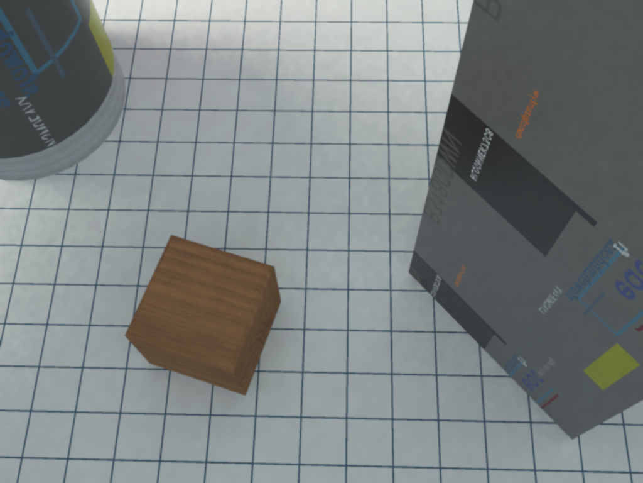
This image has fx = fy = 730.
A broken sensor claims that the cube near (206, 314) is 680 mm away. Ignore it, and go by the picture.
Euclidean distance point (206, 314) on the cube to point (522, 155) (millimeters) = 97
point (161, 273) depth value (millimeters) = 203
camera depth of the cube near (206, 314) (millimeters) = 198
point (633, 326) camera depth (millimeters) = 147
